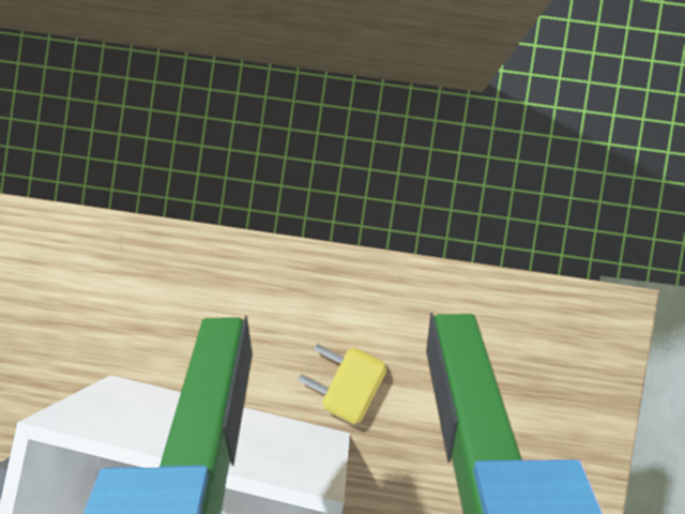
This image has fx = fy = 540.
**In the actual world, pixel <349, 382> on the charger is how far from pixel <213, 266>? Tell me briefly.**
100 millimeters

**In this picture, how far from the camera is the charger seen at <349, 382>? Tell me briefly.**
Roughly 288 millimeters from the viewpoint.

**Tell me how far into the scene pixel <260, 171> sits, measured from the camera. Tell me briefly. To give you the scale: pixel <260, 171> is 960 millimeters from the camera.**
It's 960 millimeters.

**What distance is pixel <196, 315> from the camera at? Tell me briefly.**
288 millimeters from the camera.

